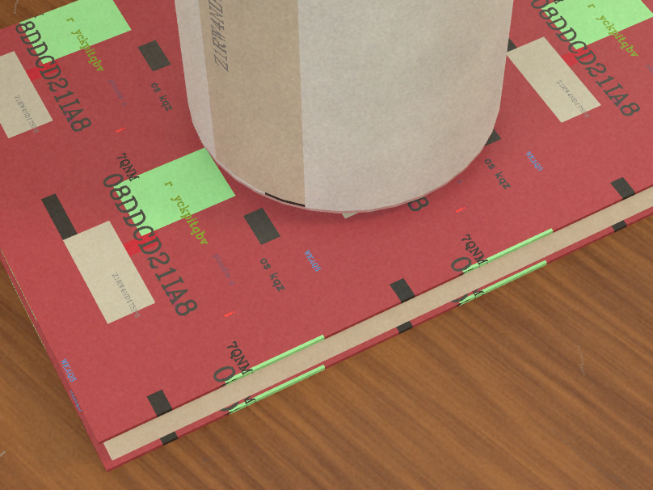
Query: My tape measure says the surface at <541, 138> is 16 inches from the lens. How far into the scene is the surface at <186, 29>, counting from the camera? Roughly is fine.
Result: roughly 14 inches
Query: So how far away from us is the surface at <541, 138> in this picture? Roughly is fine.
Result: 16 inches
